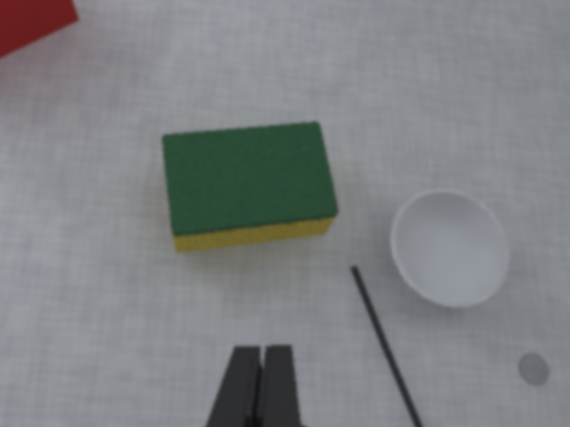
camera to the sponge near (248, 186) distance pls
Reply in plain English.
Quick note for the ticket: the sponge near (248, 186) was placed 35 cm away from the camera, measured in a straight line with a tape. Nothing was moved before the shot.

No need to estimate: it's 35 cm.

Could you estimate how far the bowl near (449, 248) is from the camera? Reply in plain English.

The depth is 39.2 cm.

